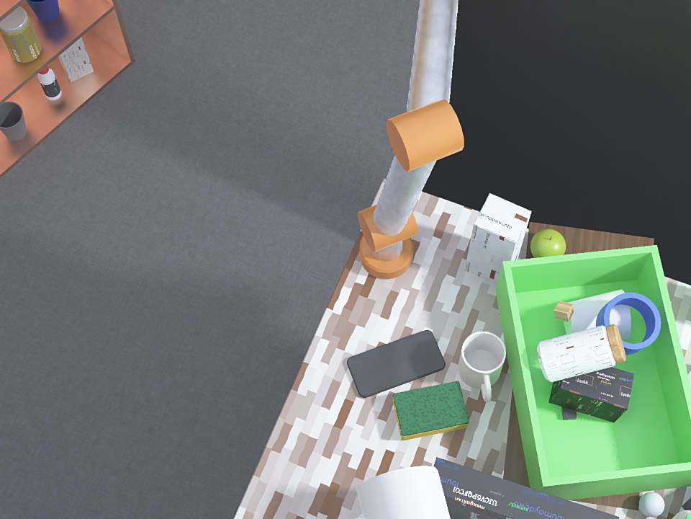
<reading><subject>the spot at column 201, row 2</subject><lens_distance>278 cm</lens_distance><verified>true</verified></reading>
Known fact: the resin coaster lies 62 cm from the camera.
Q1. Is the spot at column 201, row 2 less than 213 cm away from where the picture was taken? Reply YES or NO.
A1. NO.

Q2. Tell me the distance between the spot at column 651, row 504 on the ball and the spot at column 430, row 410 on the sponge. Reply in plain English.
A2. In the real scene, the spot at column 651, row 504 on the ball and the spot at column 430, row 410 on the sponge are separated by 30 cm, point to point.

